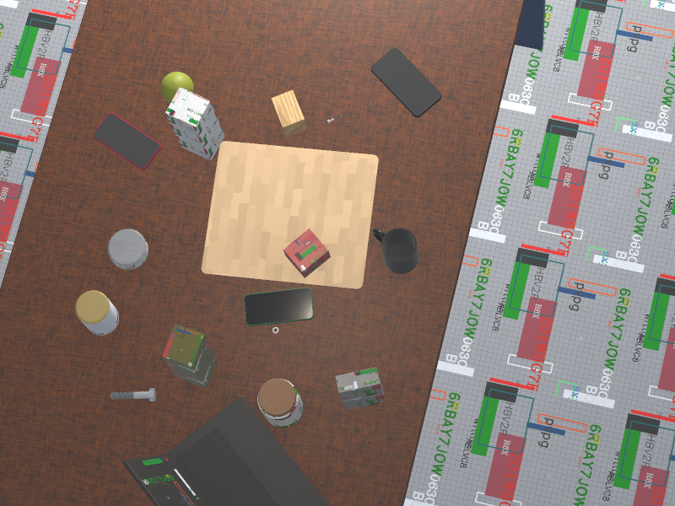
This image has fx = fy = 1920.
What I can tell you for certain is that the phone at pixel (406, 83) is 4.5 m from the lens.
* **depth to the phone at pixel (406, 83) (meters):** 4.5
